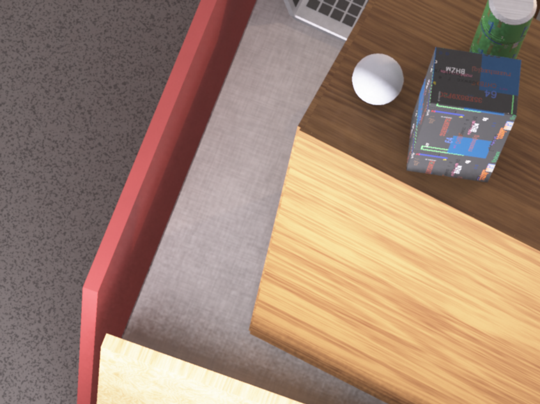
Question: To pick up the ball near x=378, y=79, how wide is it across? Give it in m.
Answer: 0.06 m

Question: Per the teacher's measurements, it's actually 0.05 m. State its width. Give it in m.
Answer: 0.05 m

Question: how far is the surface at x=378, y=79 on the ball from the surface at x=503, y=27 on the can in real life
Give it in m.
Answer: 0.14 m

